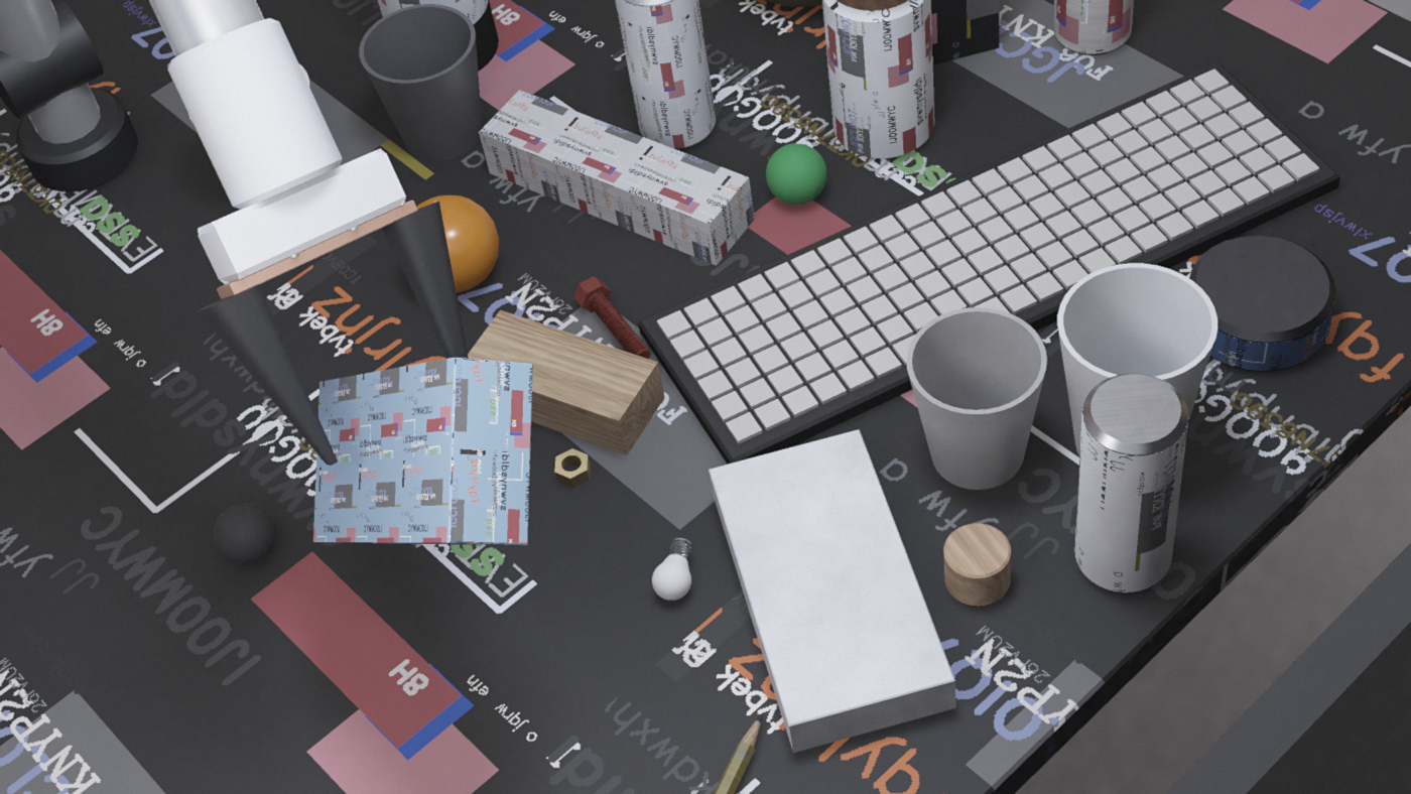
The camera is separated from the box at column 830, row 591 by 109.6 centimetres.
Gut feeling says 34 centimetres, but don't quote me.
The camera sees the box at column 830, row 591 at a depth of 109.6 centimetres.
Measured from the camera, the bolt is 126.9 centimetres away.
